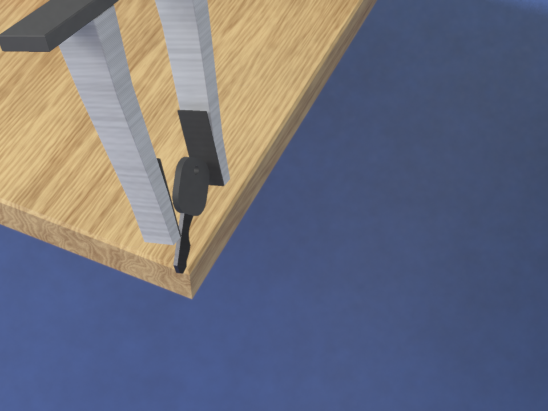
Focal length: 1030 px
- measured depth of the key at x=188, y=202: 44 cm
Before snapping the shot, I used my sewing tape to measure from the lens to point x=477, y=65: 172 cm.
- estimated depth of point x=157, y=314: 140 cm
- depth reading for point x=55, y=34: 34 cm
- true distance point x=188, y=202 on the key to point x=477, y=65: 135 cm
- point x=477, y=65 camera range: 172 cm
